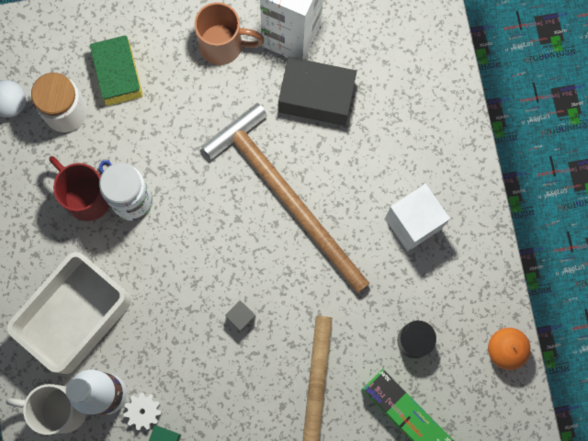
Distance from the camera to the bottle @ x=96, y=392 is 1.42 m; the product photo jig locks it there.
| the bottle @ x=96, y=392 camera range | 1.42 m. |
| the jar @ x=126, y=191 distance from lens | 1.51 m. |
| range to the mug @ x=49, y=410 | 1.59 m. |
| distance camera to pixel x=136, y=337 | 1.61 m. |
